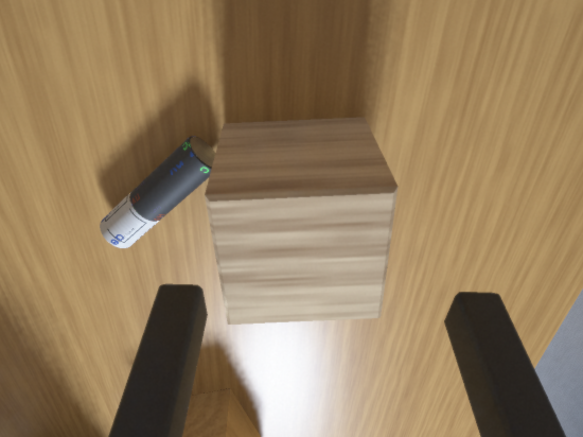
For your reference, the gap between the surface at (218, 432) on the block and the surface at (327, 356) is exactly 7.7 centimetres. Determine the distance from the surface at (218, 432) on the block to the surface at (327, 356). 7.7 centimetres.
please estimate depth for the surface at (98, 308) 22 centimetres.
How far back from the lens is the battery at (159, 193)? 16 centimetres.
